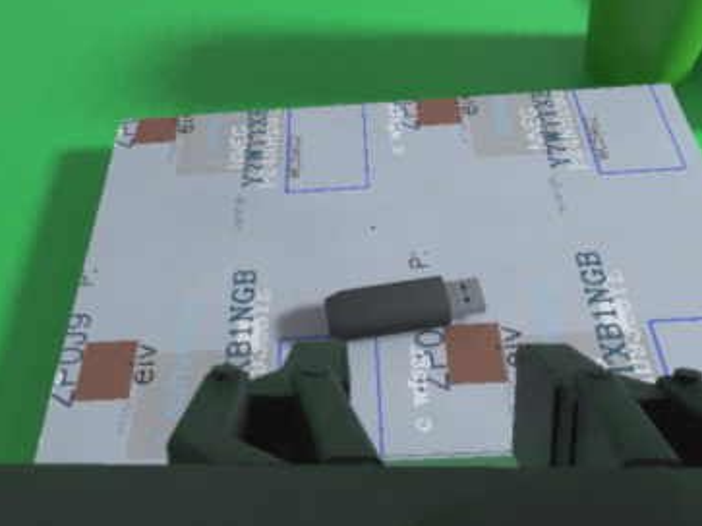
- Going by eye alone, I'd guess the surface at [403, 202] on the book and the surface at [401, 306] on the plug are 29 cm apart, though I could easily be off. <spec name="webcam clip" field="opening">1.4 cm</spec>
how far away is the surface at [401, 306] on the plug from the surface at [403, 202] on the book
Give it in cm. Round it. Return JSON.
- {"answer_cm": 6}
